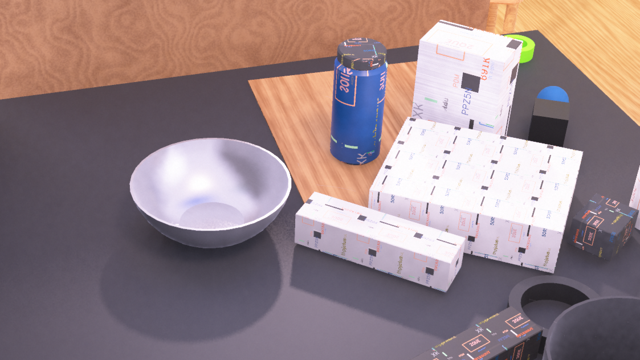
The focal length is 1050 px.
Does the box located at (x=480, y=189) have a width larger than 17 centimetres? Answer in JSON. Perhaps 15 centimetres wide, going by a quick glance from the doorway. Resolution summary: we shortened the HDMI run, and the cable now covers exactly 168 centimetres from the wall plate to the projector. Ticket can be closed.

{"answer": true}

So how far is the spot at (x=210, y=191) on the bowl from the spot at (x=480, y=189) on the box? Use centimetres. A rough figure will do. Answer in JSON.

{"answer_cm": 32}

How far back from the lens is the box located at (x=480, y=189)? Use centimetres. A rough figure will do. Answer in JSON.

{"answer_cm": 117}

